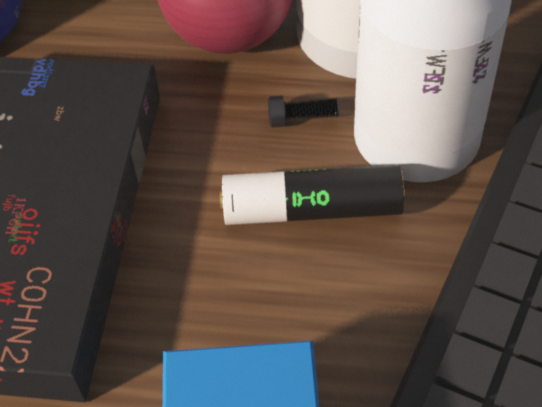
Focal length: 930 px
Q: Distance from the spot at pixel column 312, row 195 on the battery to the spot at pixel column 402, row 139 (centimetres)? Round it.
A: 4 cm
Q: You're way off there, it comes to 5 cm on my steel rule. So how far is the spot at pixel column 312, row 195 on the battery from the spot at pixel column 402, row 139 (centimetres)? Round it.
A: 5 cm
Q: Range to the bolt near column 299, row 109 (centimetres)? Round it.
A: 47 cm
